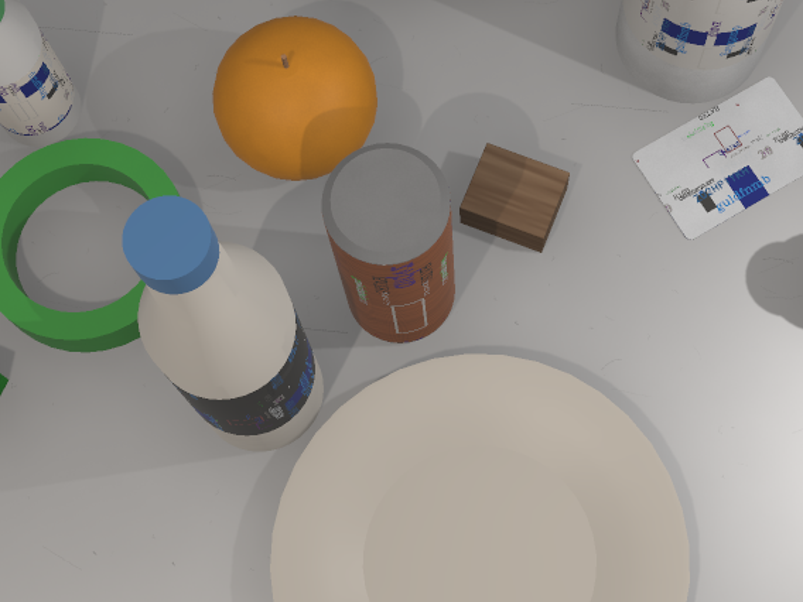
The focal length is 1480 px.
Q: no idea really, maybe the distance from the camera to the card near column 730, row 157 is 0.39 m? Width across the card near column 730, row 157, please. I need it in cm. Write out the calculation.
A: Distance ≈ 74.9 cm
Opposite edges: (705, 113), (756, 201)
Size in the image = sqrt((756 - 705)^2 + (201 - 113)^2) = 102 px
True size = distance * size in the image / focal length = 74.9 * 102 / 1480 = 5.2 cm
